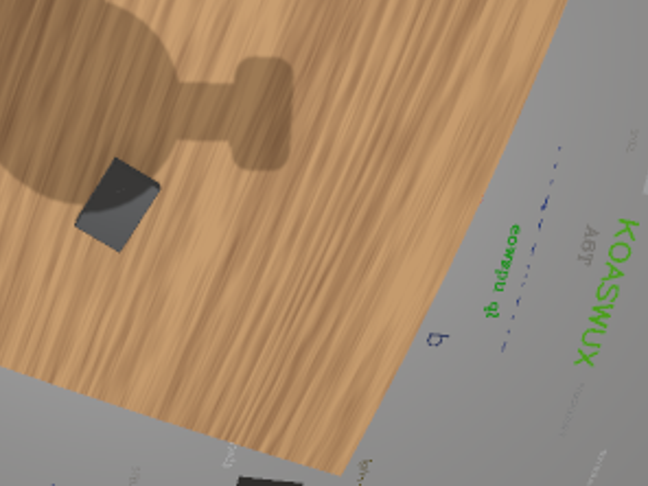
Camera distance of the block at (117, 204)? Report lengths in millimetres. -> 371 mm
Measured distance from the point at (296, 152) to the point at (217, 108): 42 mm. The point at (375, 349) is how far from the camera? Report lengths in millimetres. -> 436 mm
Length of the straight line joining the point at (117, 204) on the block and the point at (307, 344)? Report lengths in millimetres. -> 120 mm
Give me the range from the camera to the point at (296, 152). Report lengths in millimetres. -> 397 mm
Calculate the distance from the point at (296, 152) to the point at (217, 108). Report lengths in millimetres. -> 42 mm
